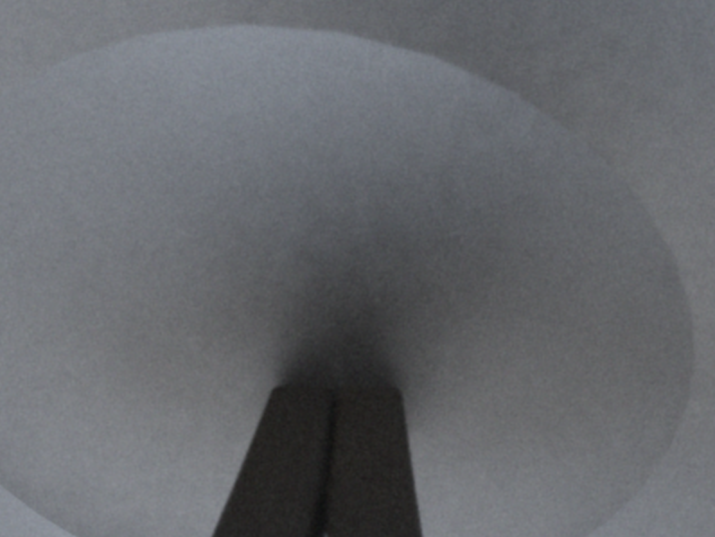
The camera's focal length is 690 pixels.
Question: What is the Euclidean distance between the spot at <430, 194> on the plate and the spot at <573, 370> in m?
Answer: 0.037 meters.

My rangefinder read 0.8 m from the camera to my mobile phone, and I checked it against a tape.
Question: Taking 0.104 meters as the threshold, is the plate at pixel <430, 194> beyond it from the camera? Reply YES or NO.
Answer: NO.

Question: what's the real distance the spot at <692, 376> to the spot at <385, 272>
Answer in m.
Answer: 0.049 meters.

